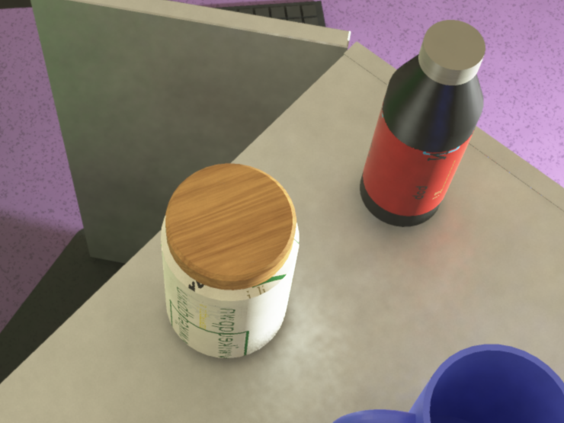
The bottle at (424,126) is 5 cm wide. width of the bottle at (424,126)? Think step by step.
True span ≈ 5.0 cm, as given
No estimate is needed, so the answer is 5.0 cm.
